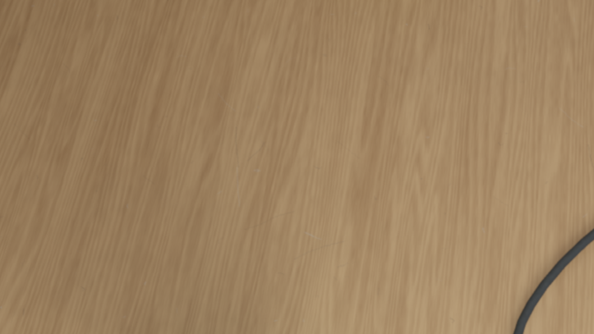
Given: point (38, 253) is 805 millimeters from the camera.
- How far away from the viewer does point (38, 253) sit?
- 805 millimeters, as you mentioned.
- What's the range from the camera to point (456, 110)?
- Depth: 802 millimeters.
